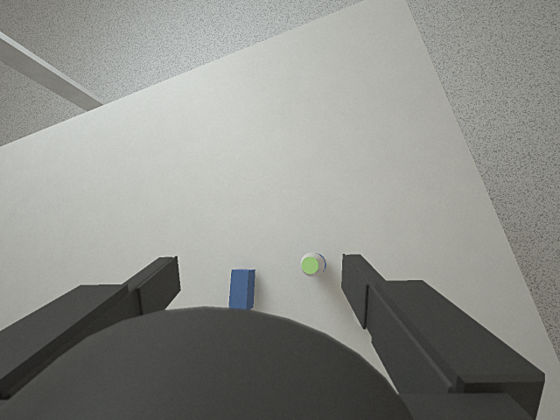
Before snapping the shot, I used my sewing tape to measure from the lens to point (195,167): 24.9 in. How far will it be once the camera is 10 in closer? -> 14.9 in.
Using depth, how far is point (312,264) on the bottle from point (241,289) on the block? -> About 7.5 in.
